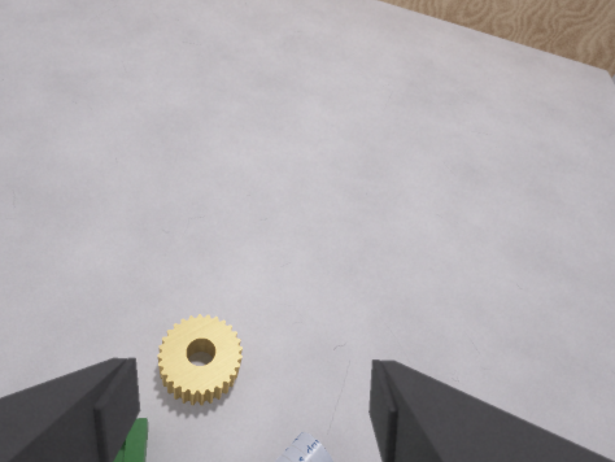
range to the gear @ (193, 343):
0.21 m.
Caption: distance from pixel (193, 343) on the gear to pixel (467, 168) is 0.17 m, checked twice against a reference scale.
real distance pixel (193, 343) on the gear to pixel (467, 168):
0.17 m.
